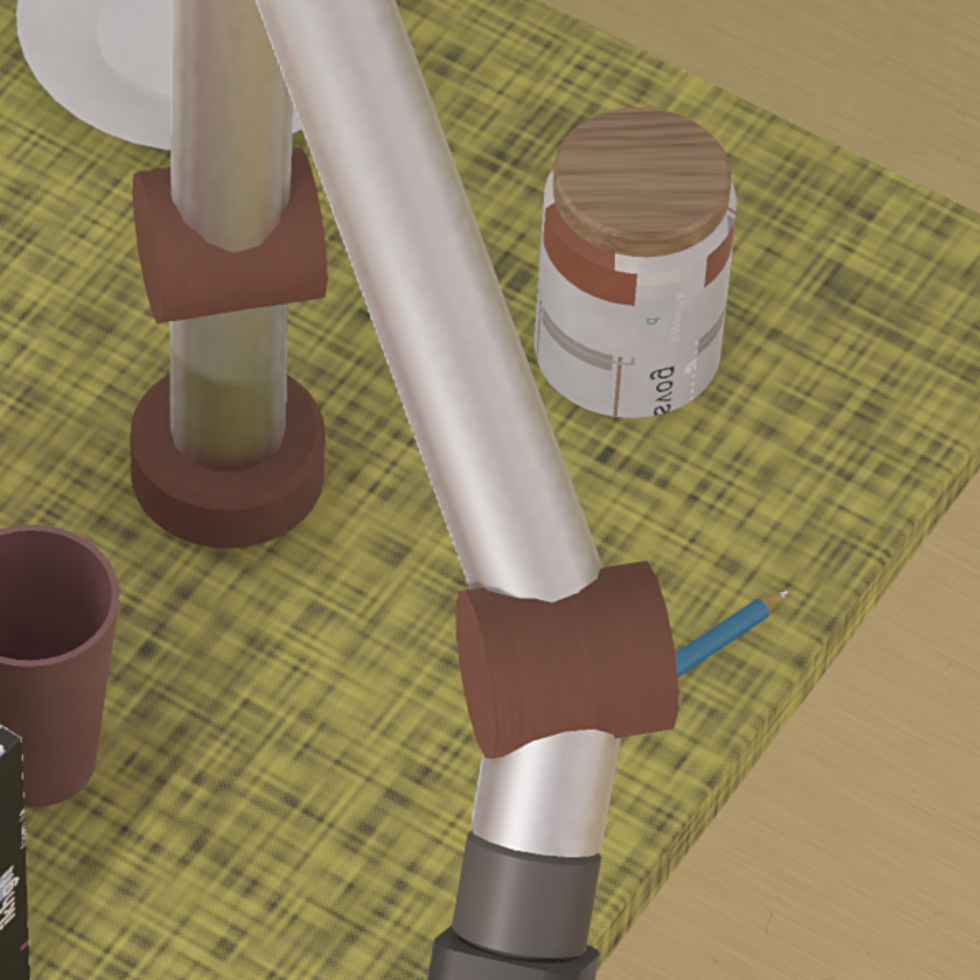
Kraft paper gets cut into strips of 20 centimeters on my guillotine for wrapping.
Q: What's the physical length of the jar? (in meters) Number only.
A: 0.14
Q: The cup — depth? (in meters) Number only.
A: 2.56
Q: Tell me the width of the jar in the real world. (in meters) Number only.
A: 0.08
